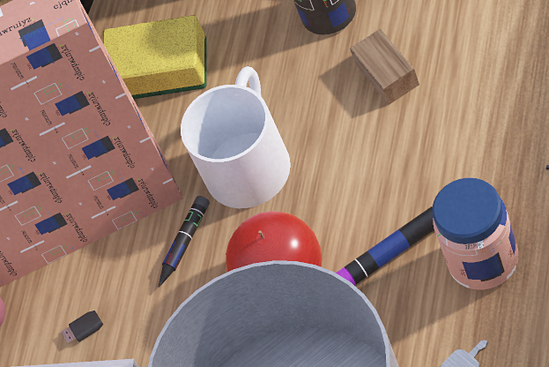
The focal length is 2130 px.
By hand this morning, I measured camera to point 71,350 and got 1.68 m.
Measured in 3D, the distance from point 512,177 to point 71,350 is 0.37 m.
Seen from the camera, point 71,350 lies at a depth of 1.68 m.
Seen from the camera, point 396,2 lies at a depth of 1.78 m.
